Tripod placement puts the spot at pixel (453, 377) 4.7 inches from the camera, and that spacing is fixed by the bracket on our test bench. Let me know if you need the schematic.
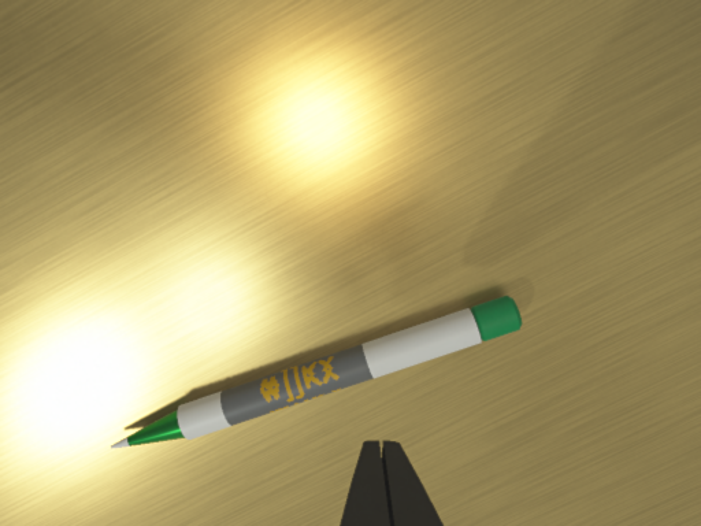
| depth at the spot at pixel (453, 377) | 4.7 inches |
